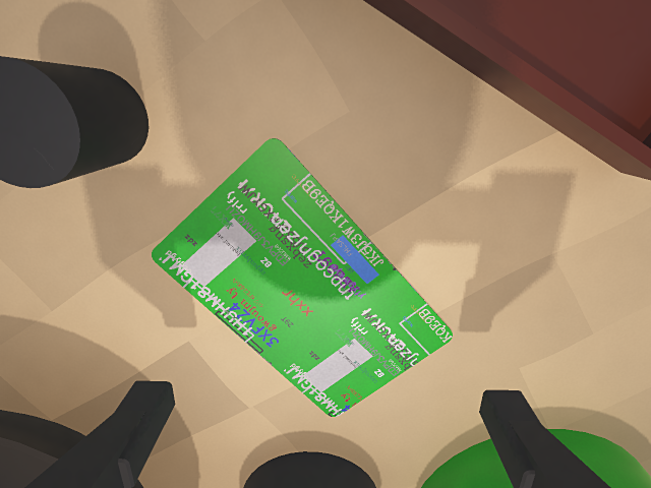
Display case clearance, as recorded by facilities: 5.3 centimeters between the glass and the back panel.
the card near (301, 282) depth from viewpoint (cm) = 12
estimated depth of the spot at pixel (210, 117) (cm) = 10.3
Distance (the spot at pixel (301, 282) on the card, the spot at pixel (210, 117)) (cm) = 5.4
